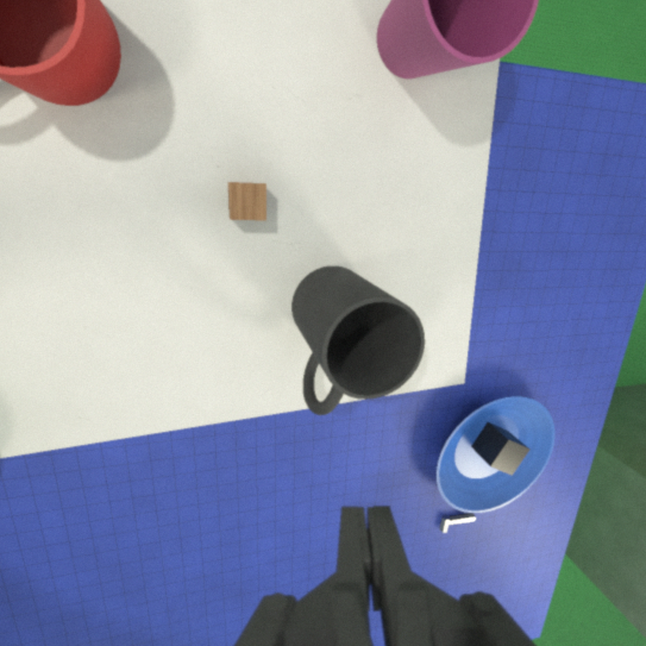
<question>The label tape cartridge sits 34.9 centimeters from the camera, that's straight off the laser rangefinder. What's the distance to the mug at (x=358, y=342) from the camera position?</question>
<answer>34.2 centimeters</answer>
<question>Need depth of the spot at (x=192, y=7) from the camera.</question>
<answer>25.8 centimeters</answer>
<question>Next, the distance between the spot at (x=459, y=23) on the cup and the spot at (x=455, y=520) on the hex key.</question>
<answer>49.6 centimeters</answer>
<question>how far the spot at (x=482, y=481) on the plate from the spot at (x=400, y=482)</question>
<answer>10.6 centimeters</answer>
